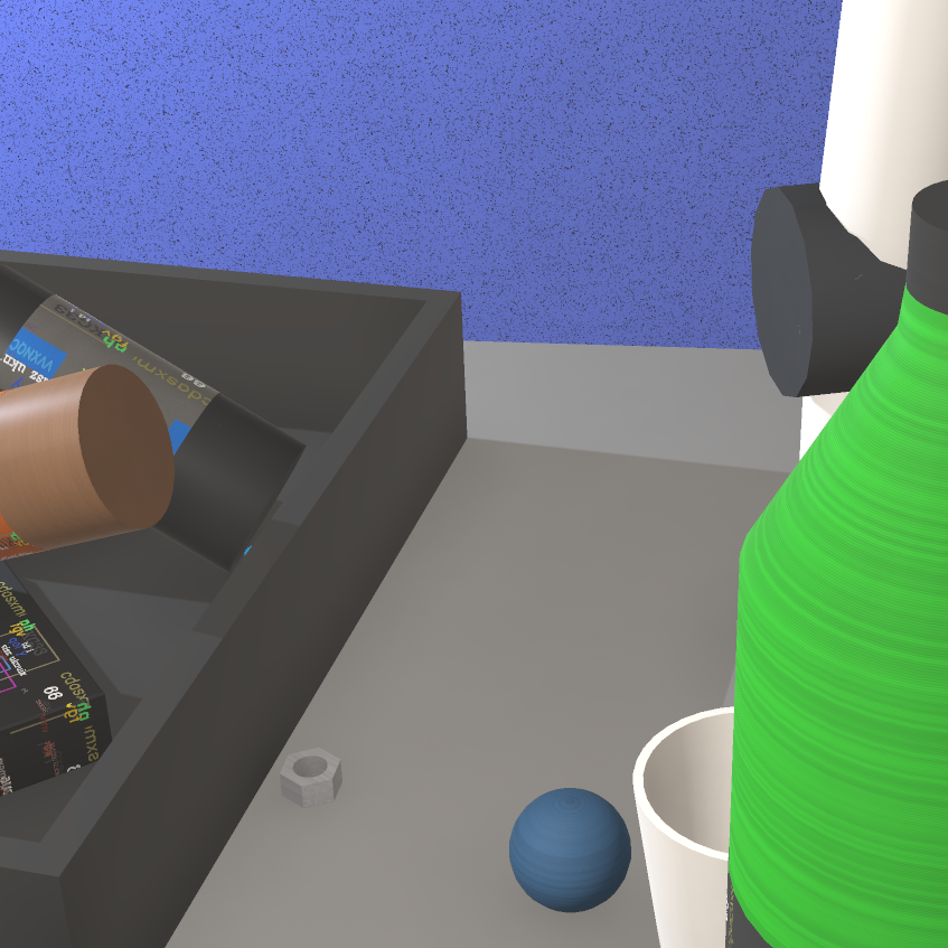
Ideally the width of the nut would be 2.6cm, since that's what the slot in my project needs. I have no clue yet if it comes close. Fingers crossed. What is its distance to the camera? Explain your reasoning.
Real size ≈ 2.1 cm
Edge pixels: (281, 784), (341, 771)
Size in pixels = √((341 - 281)² + (784 - 771)²) = 61 px
Focal length ≈ 2000 px
Distance = focal length · real size / size in pixels = 2000 · 2.1 / 61 = 68.9 cm
